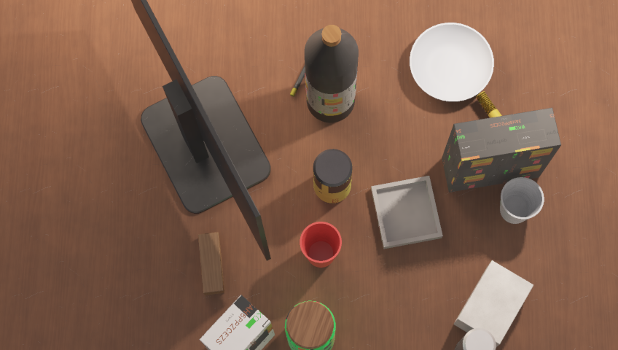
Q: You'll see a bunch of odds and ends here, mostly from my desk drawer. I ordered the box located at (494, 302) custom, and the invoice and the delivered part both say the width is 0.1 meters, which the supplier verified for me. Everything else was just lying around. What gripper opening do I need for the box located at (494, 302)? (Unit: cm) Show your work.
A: Real size = 10.0 cm, as given
There's nothing to calculate: the width is 10.0 cm.
